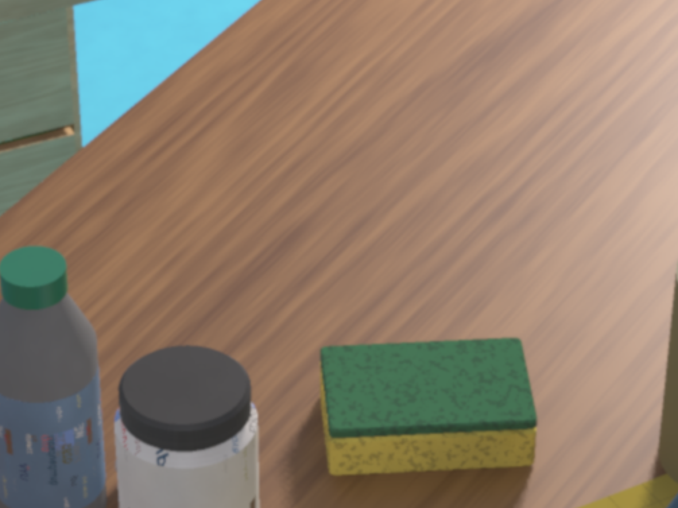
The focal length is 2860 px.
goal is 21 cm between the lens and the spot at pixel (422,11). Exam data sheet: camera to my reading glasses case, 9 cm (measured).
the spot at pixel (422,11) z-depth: 169 cm
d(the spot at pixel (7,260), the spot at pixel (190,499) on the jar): 16 cm
